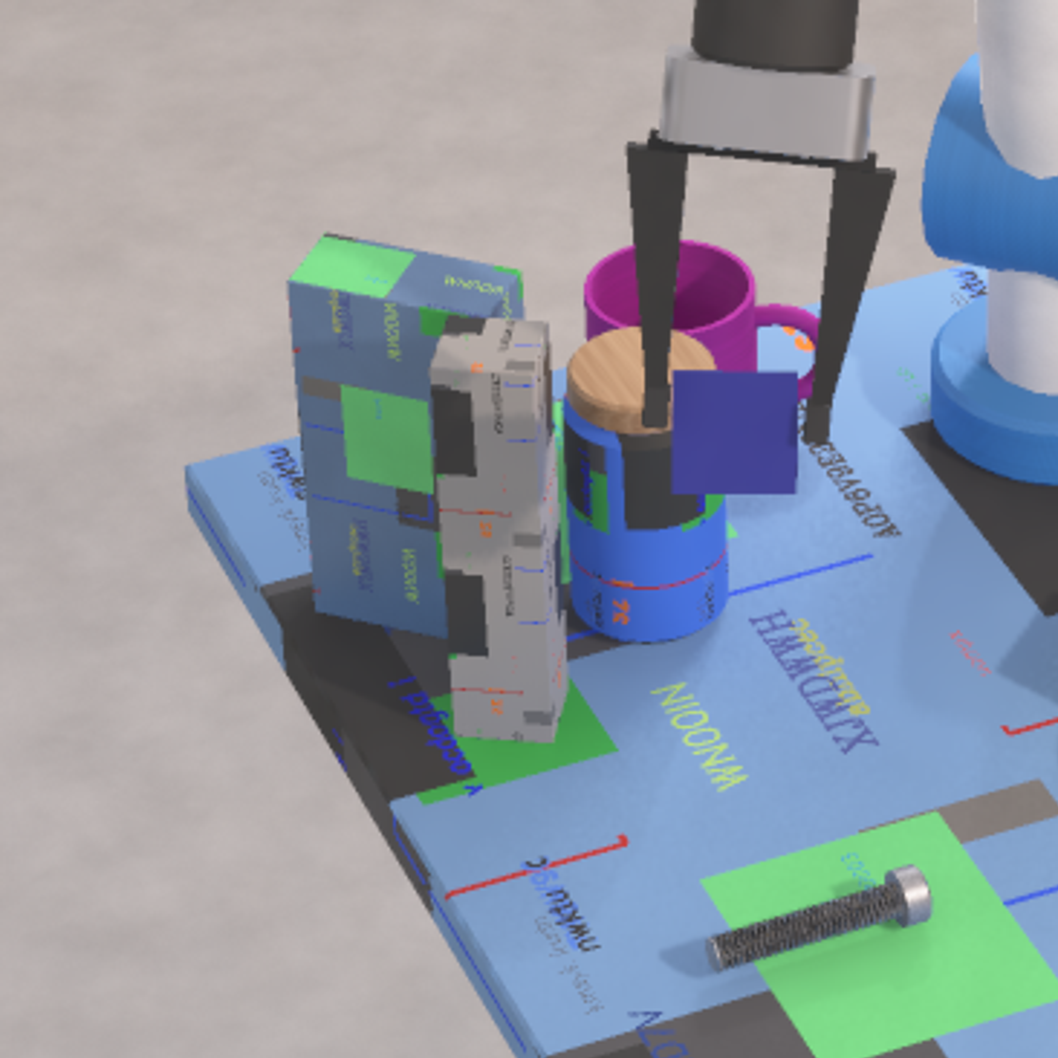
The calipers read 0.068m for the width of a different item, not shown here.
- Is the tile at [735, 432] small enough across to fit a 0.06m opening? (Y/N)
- Y
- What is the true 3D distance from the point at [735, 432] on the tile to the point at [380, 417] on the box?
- 0.25m
